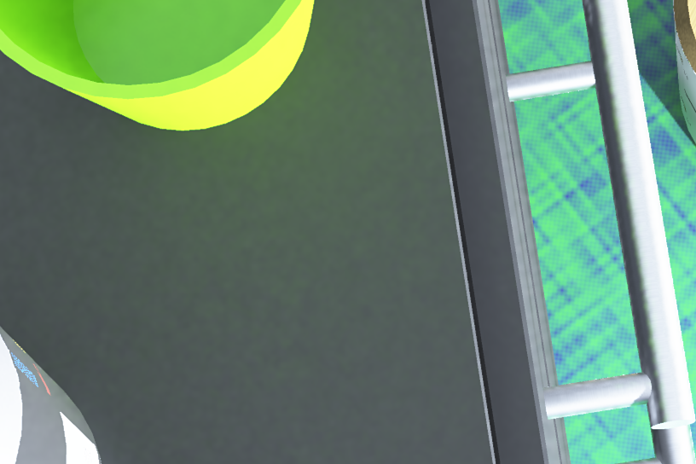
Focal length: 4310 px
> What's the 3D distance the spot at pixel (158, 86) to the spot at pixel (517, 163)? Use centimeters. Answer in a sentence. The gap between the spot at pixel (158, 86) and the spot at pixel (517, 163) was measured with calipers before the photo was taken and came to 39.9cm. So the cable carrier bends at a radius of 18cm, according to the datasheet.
Between the spot at pixel (158, 86) and the spot at pixel (517, 163), the distance is 39.9cm.
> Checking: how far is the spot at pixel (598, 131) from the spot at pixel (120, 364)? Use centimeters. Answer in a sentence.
Measured in 3D, the distance from the spot at pixel (598, 131) to the spot at pixel (120, 364) is 47.4cm.
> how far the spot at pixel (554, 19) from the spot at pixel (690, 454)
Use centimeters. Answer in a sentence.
The direct distance between the spot at pixel (554, 19) and the spot at pixel (690, 454) works out to 23.7cm.
